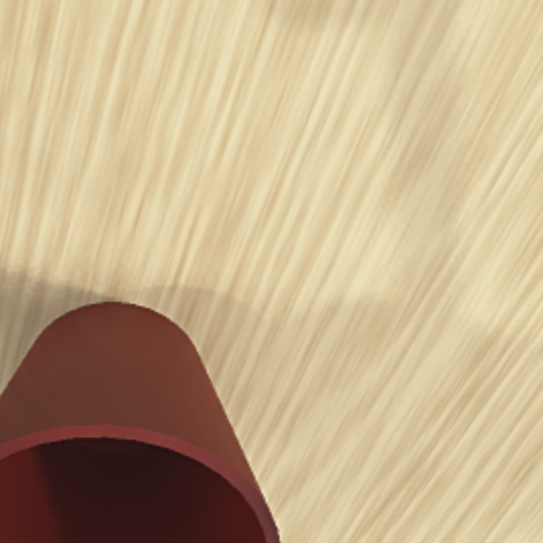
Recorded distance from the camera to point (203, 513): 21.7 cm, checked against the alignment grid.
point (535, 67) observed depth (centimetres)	22.5
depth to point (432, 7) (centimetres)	21.3
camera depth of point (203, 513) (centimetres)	21.7
